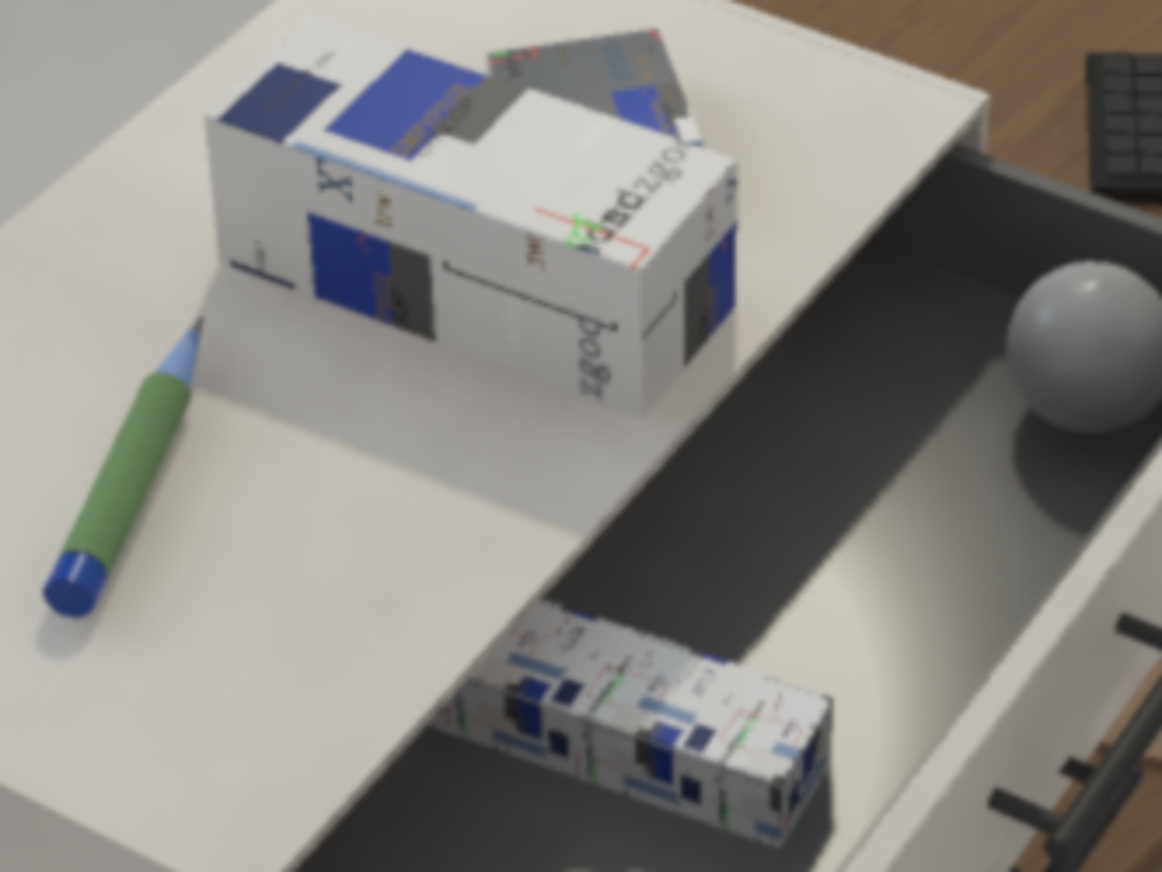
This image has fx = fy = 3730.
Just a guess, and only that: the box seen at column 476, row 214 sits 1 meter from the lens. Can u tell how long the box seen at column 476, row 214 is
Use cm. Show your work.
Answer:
Depth: about 137.6 cm
Opposite edges: (203, 118), (733, 305)
Apparent size = sqrt((733 - 203)^2 + (305 - 118)^2) = 562 px
Real size = depth * apparent size / focal length = 137.6 * 562 / 3730 = 20.7 cm
